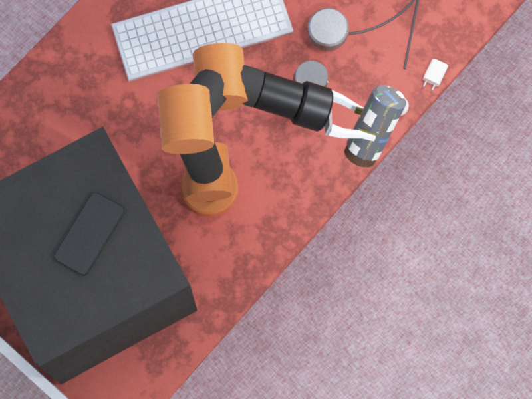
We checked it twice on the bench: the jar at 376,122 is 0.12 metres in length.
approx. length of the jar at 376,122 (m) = 0.12
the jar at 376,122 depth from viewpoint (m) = 1.96
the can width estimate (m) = 0.07
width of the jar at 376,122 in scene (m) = 0.05
